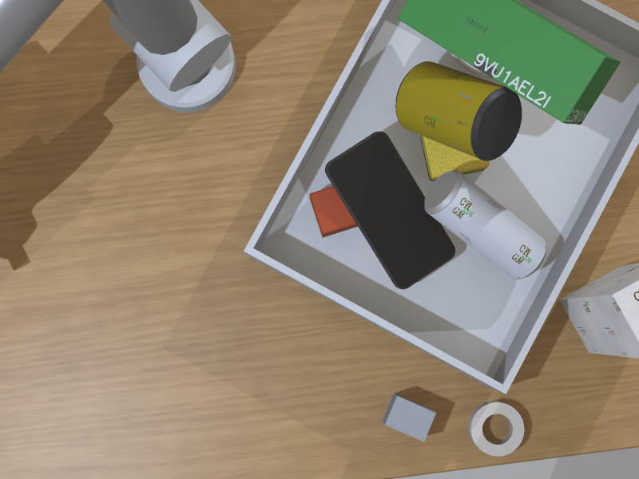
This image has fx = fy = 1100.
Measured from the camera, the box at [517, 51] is 104 cm away.
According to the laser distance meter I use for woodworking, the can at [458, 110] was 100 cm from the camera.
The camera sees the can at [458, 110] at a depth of 100 cm.
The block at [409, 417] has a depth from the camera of 107 cm.
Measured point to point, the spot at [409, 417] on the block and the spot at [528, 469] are 76 cm apart.
